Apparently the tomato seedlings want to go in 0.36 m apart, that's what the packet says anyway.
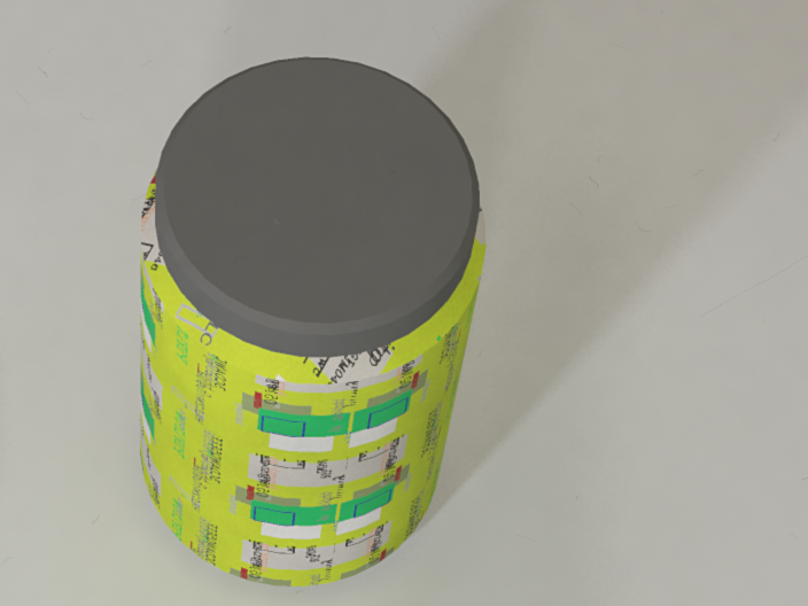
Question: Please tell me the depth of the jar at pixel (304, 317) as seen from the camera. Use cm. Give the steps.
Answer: Actual span ≈ 8.0 cm
Endpoints: (140, 321), (471, 321)
Span in the image = 471 - 140 = 331 px
Focal length ≈ 2830 px
Distance = focal length * actual span / span in the image = 2830 * 8.0 / 331 = 68.4 cm
